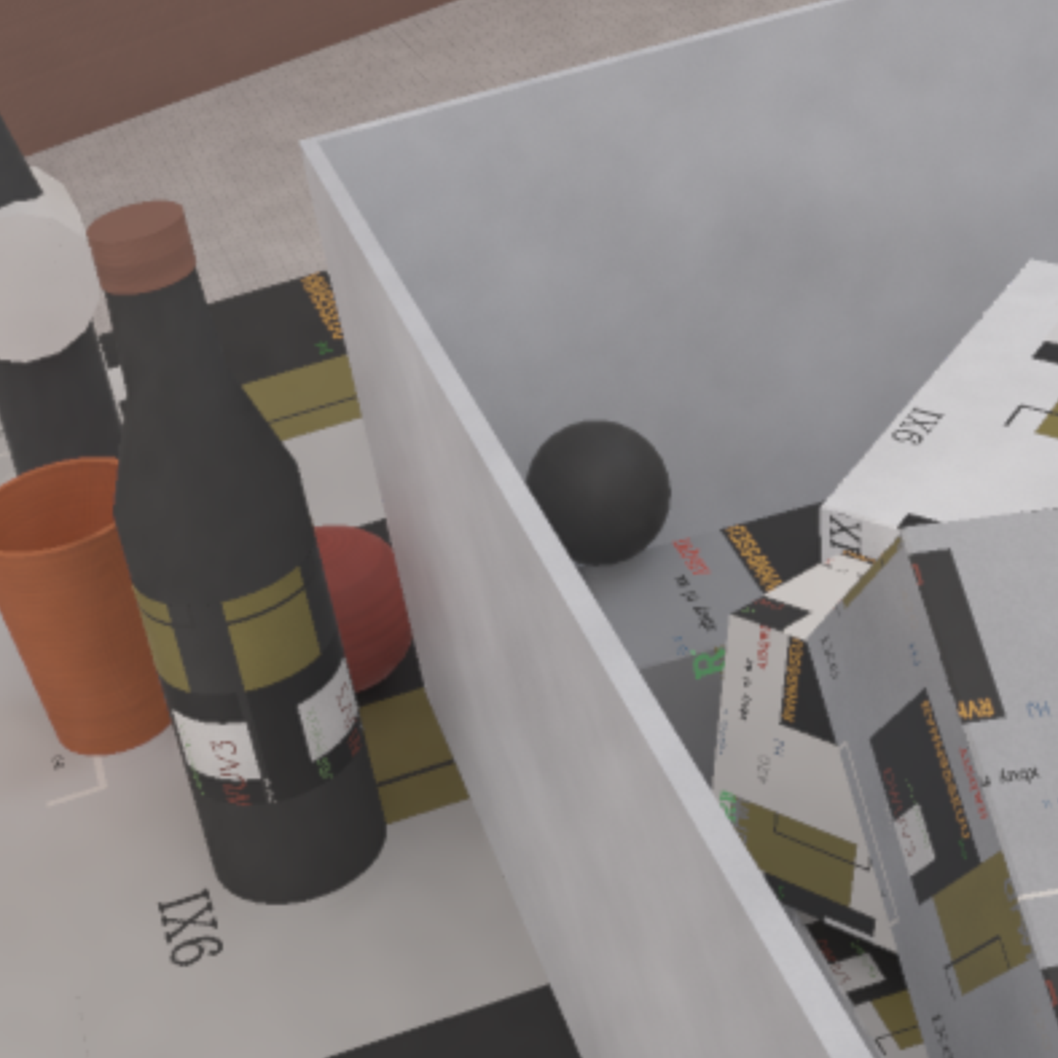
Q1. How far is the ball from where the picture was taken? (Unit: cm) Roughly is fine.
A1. 69 centimeters

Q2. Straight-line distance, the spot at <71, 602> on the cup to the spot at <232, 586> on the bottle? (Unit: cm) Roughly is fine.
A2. 13 centimeters

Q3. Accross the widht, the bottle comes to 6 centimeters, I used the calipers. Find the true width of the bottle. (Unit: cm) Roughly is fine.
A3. 6 centimeters

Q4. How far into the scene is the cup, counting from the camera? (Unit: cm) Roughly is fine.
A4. 80 centimeters

